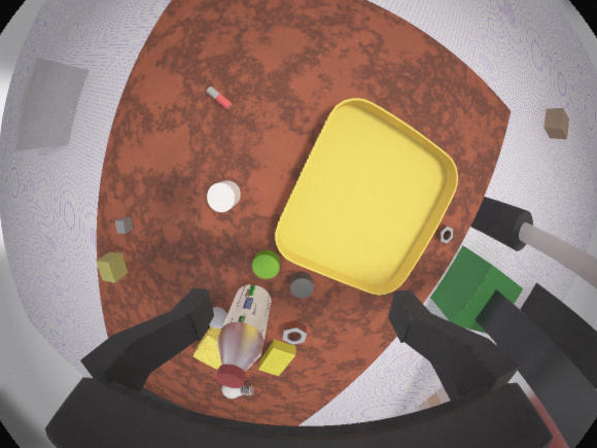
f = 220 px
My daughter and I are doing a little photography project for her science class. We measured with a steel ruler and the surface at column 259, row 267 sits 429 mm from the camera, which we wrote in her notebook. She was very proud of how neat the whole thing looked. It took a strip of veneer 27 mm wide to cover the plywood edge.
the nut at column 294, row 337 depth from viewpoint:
495 mm
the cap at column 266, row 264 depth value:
427 mm
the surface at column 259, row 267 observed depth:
429 mm
